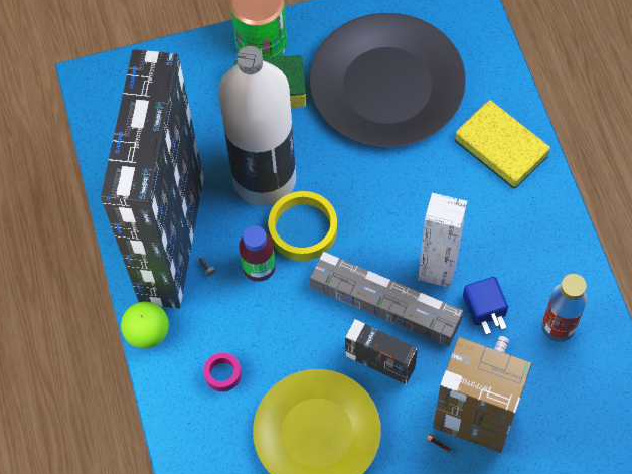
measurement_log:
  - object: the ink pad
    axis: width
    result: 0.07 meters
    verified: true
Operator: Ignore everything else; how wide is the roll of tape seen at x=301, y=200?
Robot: approx. 0.09 meters
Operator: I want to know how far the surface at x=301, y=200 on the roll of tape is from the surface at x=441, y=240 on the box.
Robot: approx. 0.25 meters
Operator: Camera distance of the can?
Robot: approx. 1.92 meters
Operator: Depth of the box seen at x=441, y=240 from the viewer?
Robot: approx. 1.74 meters
